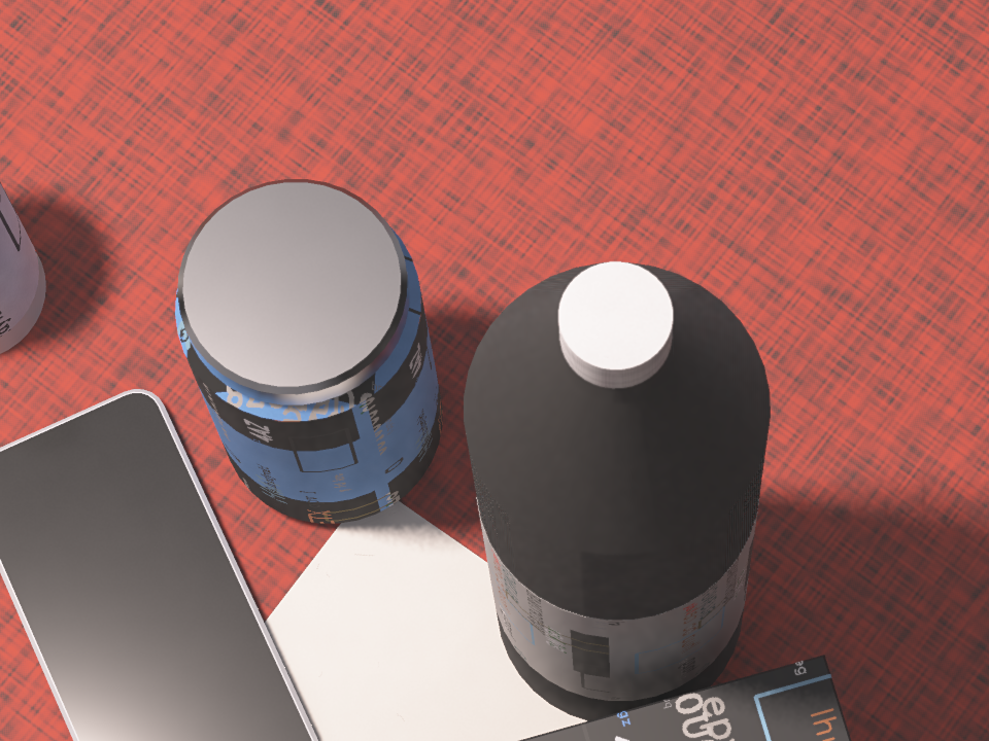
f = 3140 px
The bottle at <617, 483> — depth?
865mm.
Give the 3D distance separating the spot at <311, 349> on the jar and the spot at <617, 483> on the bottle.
165mm.
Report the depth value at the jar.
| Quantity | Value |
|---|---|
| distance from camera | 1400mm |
1400mm.
